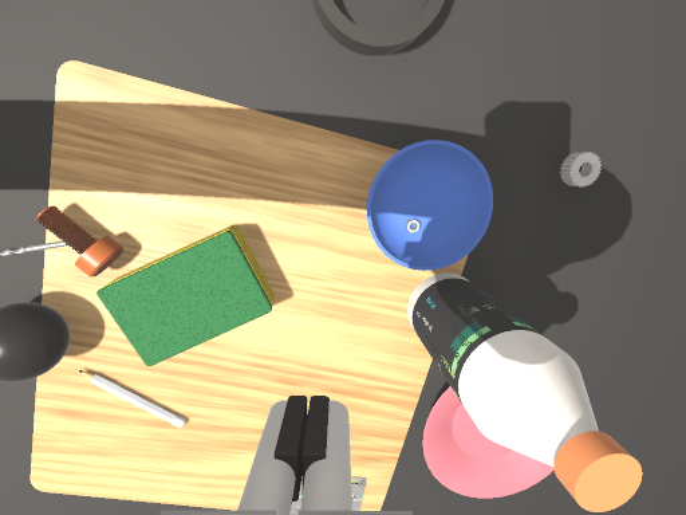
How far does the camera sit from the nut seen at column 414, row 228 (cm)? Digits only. 30.3
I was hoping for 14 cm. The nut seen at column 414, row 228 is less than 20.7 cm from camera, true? no
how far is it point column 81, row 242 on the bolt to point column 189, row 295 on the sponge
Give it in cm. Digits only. 8.4
